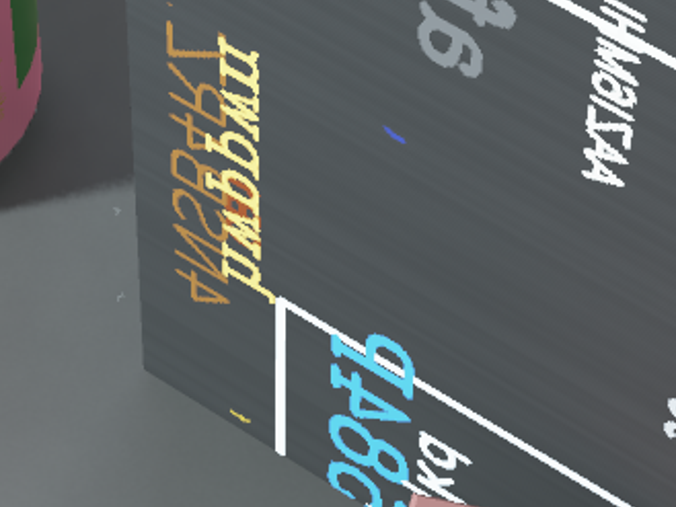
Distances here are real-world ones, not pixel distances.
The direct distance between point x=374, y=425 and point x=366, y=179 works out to 51 millimetres.
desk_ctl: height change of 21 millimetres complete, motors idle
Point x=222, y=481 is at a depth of 477 millimetres.
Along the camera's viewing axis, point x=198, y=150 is 438 millimetres out.
